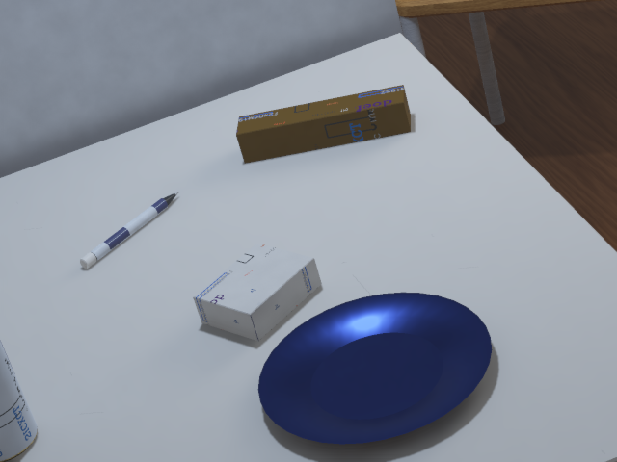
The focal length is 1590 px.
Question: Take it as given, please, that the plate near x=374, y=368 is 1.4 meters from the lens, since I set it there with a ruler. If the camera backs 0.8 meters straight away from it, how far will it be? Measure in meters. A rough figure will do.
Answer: 2.2 meters

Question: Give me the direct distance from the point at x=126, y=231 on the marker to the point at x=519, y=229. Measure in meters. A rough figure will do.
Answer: approx. 0.4 meters

